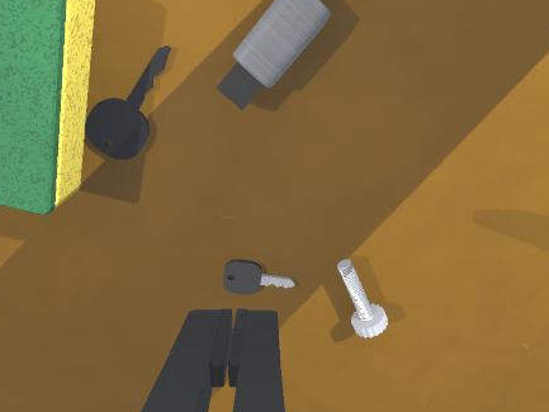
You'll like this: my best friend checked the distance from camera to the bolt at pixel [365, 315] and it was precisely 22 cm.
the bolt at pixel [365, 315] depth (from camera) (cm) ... 22
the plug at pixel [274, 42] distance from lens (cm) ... 16
